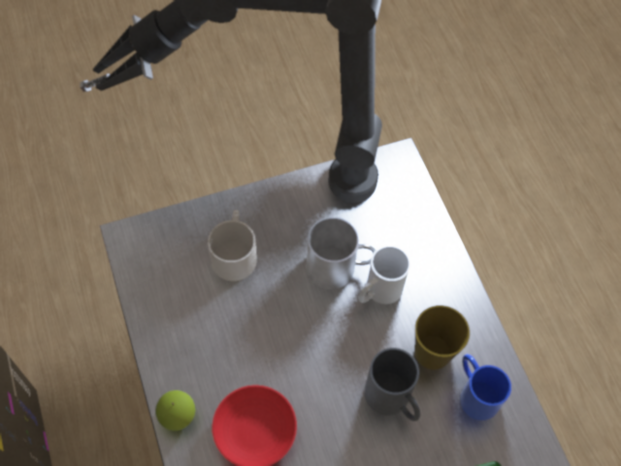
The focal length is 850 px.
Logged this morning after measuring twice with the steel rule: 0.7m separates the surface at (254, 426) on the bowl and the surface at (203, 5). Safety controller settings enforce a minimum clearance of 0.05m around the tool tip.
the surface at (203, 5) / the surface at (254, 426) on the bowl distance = 0.7m
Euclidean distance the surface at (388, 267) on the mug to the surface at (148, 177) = 1.15m
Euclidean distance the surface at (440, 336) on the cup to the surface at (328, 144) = 1.18m
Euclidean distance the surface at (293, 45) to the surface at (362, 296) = 1.48m
